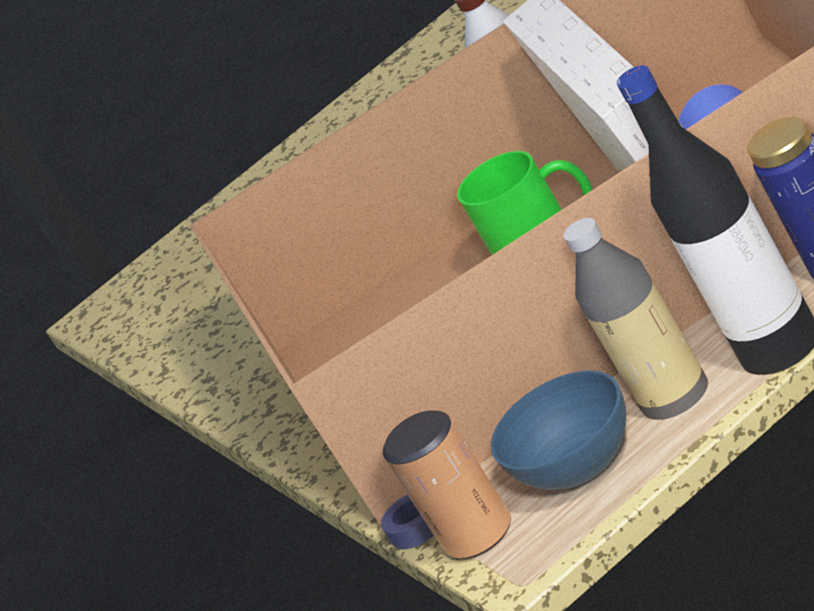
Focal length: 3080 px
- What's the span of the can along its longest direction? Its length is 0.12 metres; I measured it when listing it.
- It's 0.12 metres long.
